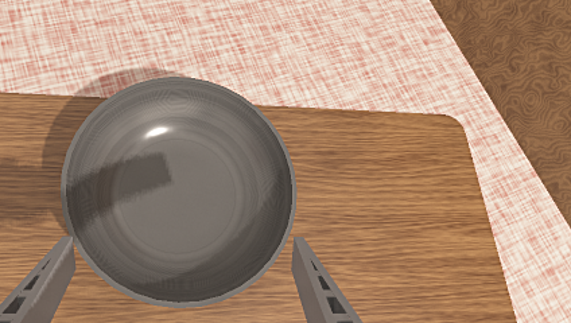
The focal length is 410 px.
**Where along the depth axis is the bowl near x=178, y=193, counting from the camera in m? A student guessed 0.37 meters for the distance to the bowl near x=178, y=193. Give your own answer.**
0.275 metres

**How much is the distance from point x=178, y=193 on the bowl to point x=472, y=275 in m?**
0.227 metres

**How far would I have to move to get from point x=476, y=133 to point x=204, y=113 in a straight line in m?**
0.243 metres

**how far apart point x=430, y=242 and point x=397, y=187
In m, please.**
0.046 metres

